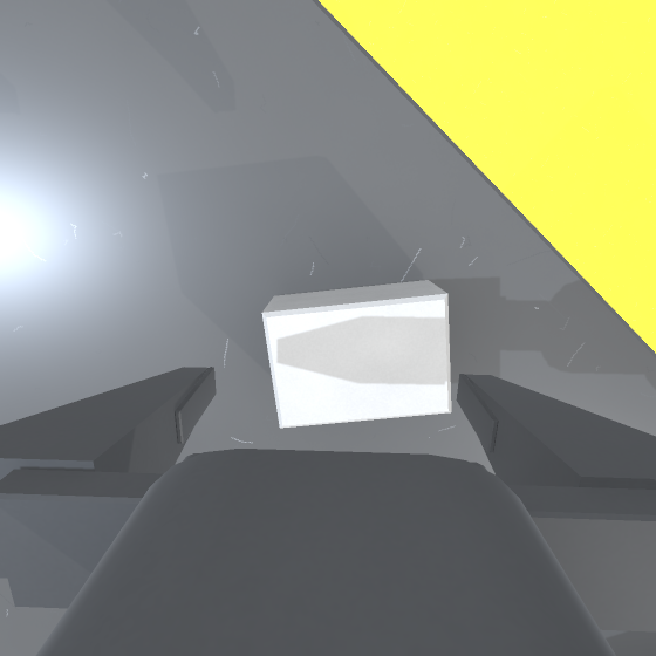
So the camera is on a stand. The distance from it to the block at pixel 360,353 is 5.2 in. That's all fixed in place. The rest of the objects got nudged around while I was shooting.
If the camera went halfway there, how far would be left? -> 2.6 in
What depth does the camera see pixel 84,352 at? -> about 6.5 in
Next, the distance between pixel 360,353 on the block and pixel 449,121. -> about 37.4 in
